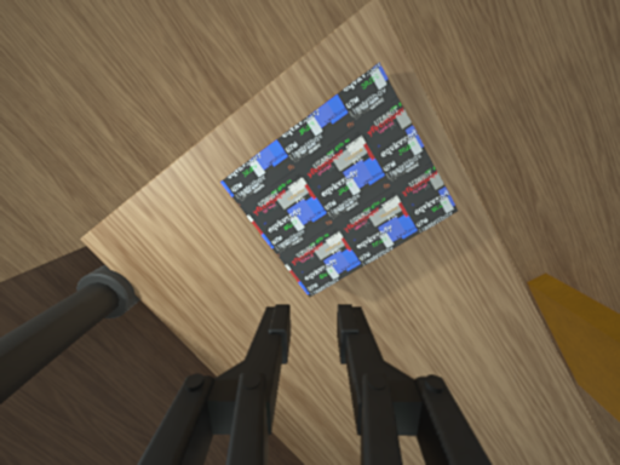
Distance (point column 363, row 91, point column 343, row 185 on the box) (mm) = 109
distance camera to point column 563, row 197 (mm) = 1069
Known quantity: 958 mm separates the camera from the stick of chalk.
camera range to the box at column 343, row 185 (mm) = 333
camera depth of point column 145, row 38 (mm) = 942
